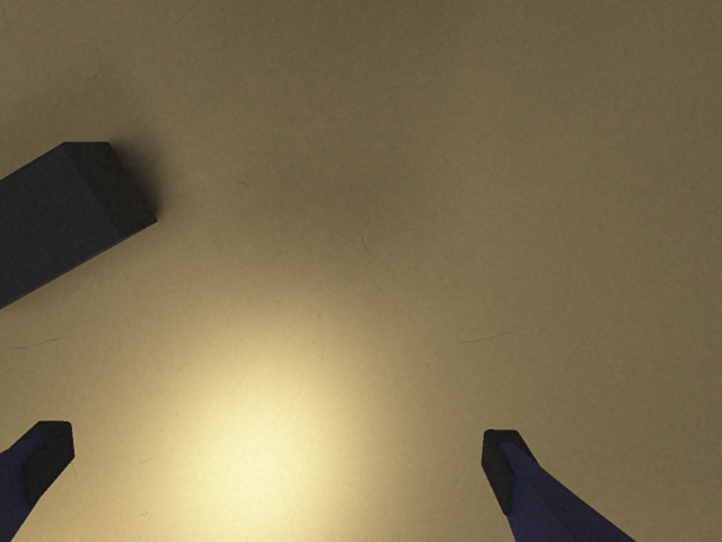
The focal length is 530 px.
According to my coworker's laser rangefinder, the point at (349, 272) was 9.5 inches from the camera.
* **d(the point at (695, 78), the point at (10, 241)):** 11.1 inches
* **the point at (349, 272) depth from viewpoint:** 9.5 inches
